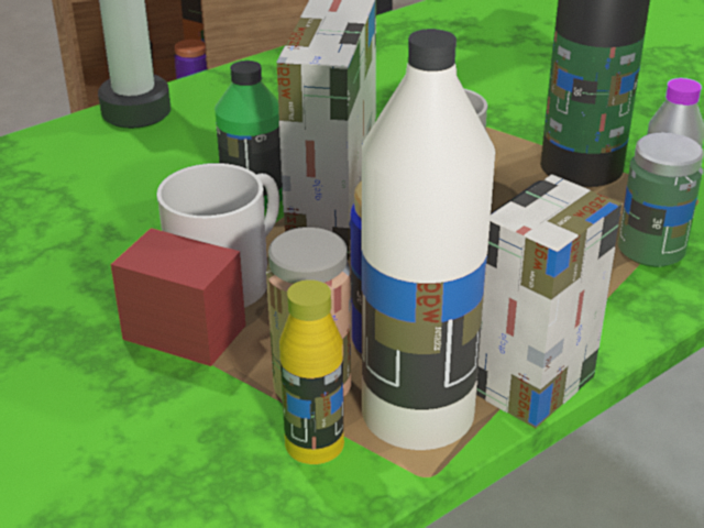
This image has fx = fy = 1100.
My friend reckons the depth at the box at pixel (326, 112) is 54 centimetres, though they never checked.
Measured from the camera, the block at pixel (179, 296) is 88 centimetres away.
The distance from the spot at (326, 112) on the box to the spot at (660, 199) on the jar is 31 centimetres.
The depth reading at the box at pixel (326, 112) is 94 centimetres.
